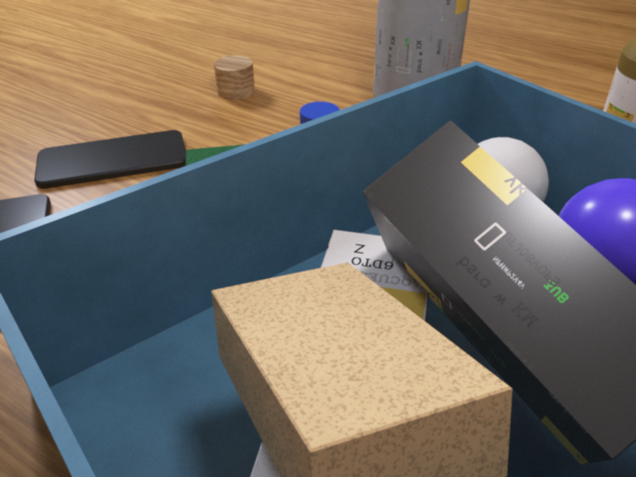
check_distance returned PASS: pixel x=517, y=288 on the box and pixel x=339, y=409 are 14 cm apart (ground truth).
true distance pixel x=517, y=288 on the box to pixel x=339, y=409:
14 cm.
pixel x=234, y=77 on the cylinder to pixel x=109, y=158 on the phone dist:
23 cm.
